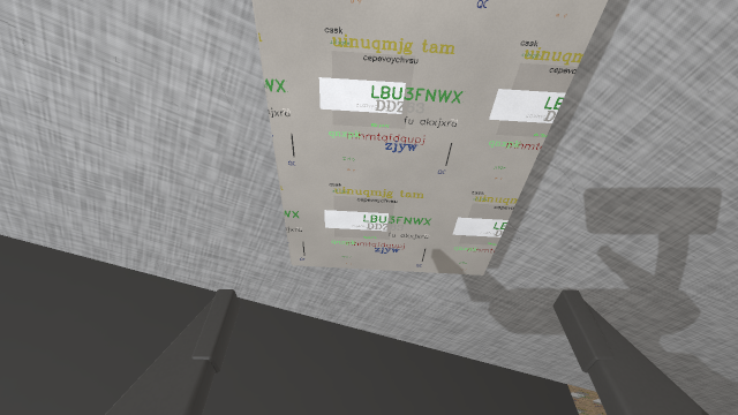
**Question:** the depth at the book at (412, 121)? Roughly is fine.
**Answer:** 7 inches.

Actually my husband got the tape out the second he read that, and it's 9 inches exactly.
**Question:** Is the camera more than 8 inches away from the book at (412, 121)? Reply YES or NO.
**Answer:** YES.

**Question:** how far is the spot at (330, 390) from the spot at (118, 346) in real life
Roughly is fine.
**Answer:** 16 inches.

